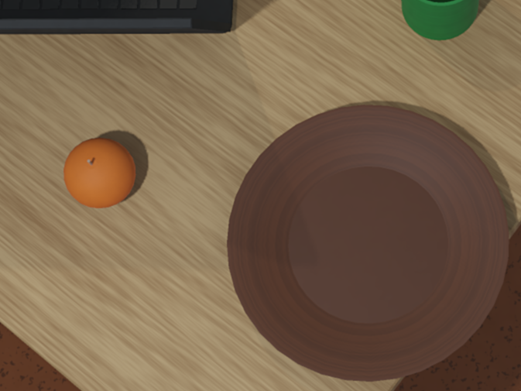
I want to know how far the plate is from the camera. 1.13 meters
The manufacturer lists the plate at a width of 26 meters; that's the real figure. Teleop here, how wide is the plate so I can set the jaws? I think there's been a mix-up: it looks like 0.248 meters, not 26 meters.
